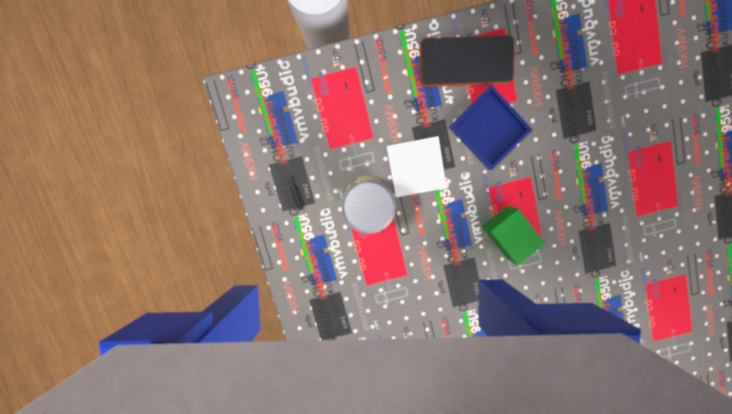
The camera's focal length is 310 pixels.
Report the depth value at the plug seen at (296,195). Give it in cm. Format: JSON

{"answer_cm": 47.2}

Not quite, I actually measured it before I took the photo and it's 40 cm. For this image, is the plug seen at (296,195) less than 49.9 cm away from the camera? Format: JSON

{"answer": true}

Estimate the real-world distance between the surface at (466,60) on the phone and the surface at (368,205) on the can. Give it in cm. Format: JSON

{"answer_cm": 23.3}

